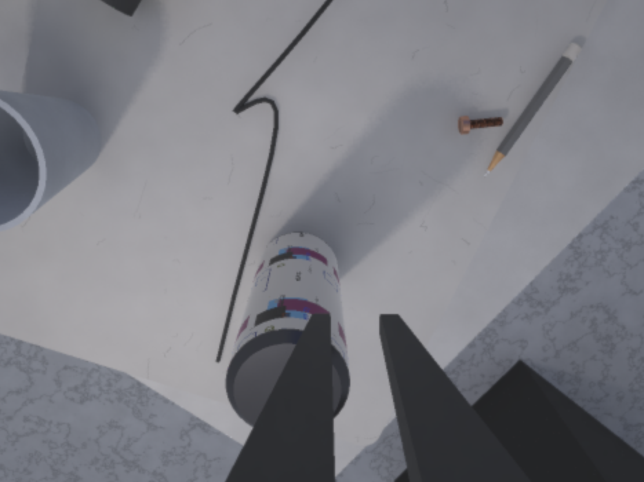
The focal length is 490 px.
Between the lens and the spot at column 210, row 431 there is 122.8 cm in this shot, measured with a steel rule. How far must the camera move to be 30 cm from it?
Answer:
It works out to 92.8 cm.
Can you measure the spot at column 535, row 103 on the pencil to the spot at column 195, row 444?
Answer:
Straight-line distance, the spot at column 535, row 103 on the pencil to the spot at column 195, row 444: 122.4 cm.
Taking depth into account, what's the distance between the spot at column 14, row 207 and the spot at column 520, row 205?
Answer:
In the real scene, the spot at column 14, row 207 and the spot at column 520, row 205 are separated by 24.4 cm, point to point.
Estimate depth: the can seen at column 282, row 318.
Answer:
Along the camera's viewing axis, the can seen at column 282, row 318 is 17.3 cm out.
